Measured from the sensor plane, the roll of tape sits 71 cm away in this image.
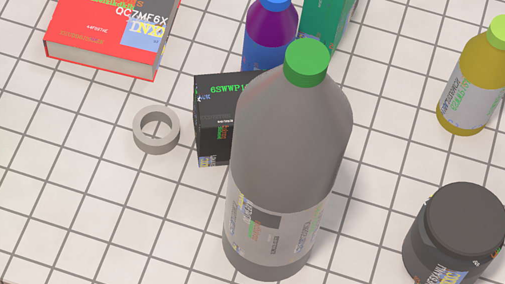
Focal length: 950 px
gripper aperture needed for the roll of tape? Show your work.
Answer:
Distance ≈ 71.0 cm (as stated)
Endpoints: (132, 129), (179, 129)
Apparent size = 179 - 132 = 47 px
Real size = distance × apparent size / focal length = 71.0 × 47 / 950 = 3.5 cm
